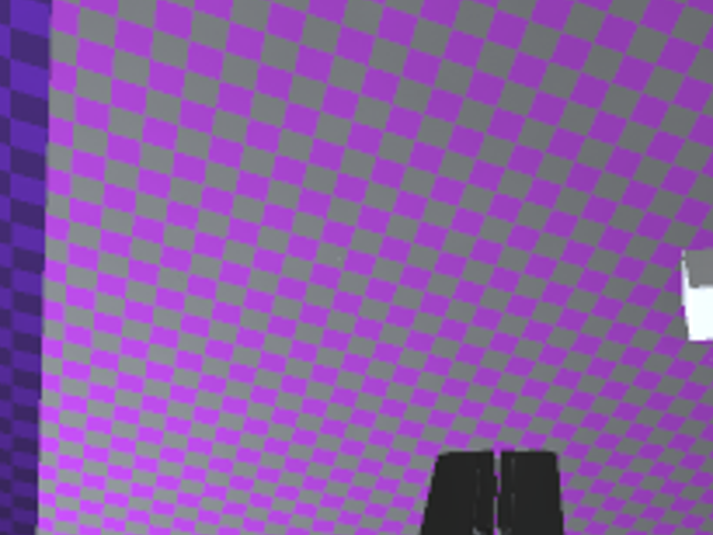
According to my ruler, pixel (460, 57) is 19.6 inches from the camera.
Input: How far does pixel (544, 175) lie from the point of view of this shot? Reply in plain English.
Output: Pixel (544, 175) has a depth from the camera of 21.1 inches.
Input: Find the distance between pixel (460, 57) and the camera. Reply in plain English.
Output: Relative to the camera, pixel (460, 57) sits at a depth of 19.6 inches.
